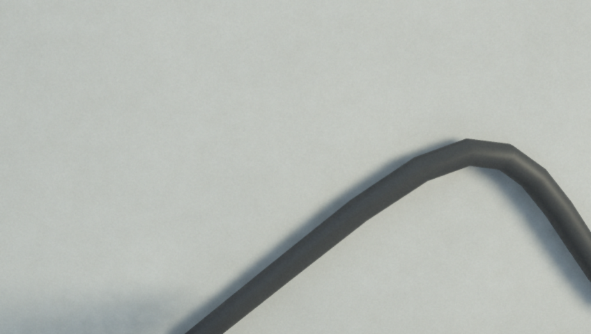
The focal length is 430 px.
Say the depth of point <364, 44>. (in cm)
Around 10.3 centimeters.
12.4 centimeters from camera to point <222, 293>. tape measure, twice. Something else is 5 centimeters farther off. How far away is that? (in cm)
Going by the figure you gave, it's 17.4 centimeters.
